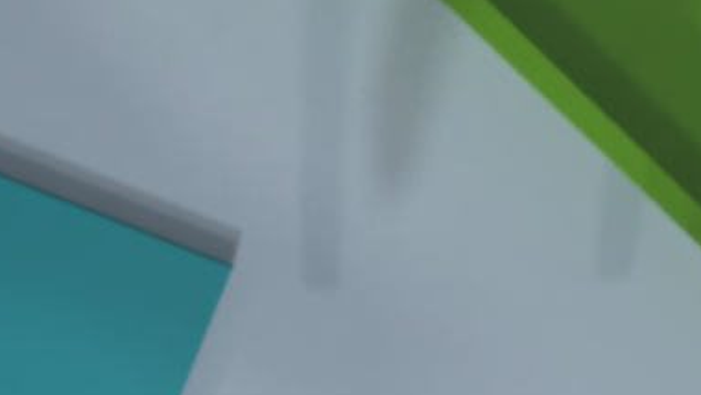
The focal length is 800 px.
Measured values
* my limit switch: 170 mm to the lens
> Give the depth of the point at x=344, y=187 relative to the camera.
Measured from the camera, the point at x=344, y=187 is 146 mm away.
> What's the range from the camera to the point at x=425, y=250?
The distance between the lens and the point at x=425, y=250 is 148 mm.
